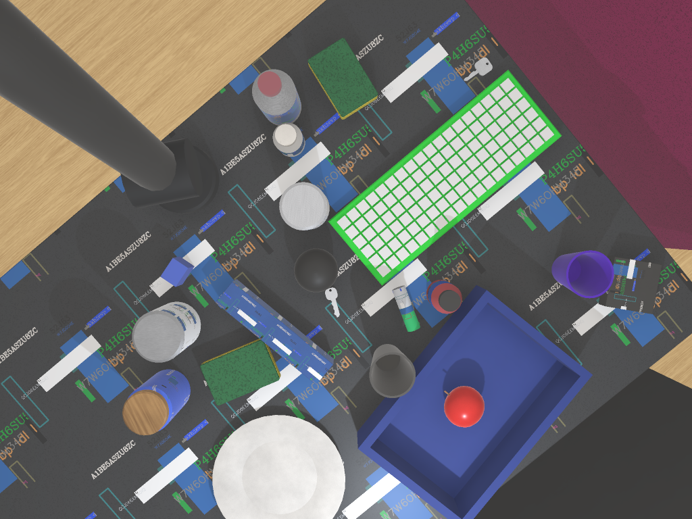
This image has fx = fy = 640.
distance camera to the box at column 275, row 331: 0.964 m
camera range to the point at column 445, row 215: 0.978 m
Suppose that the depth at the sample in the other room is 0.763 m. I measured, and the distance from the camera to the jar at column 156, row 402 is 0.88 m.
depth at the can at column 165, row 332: 0.895 m
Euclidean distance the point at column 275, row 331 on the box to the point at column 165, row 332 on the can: 0.162 m
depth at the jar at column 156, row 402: 0.88 m
